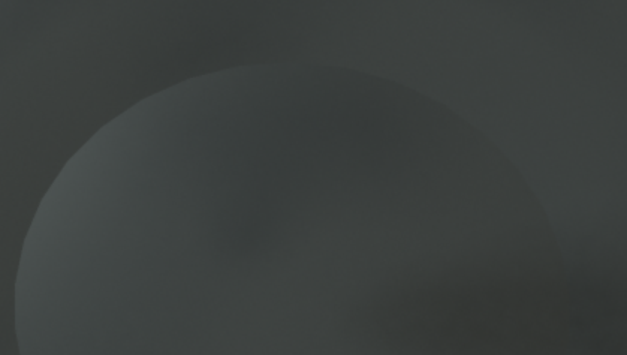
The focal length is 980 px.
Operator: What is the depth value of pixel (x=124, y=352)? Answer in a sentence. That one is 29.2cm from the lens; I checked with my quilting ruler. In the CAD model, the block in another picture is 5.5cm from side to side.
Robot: The camera sees pixel (x=124, y=352) at a depth of 29.2cm.
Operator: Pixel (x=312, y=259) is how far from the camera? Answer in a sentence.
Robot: Relative to the camera, pixel (x=312, y=259) sits at a depth of 28.2cm.
